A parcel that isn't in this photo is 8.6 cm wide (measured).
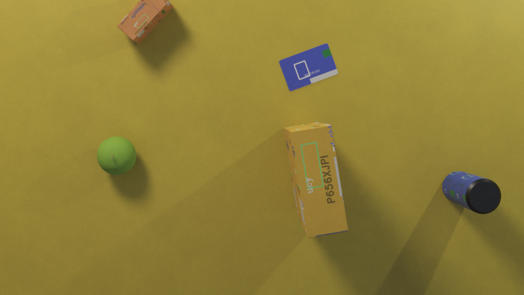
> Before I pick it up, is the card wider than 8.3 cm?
No
